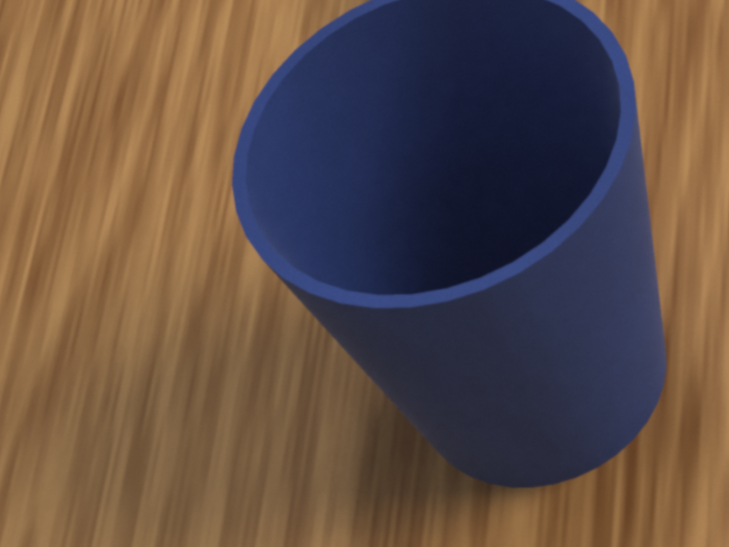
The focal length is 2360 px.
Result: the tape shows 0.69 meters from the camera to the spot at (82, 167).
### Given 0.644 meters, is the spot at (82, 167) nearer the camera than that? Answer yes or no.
No.

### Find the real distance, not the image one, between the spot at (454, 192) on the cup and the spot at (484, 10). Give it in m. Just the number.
0.059

